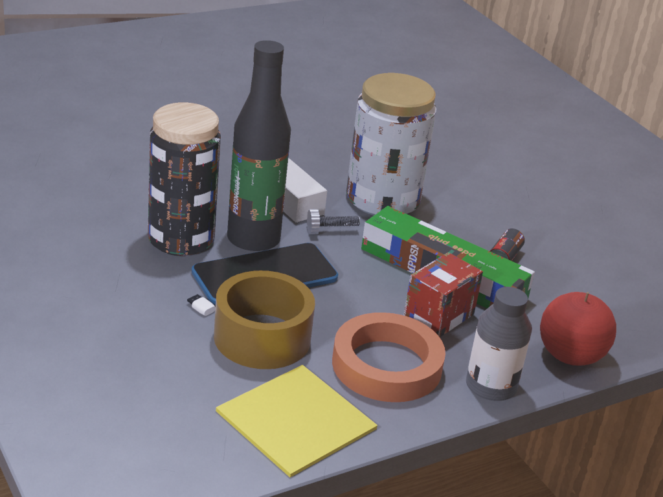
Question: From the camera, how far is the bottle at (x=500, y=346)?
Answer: Approx. 113.1 cm.

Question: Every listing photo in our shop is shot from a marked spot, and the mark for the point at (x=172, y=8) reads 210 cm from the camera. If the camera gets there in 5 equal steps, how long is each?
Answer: 42 cm.

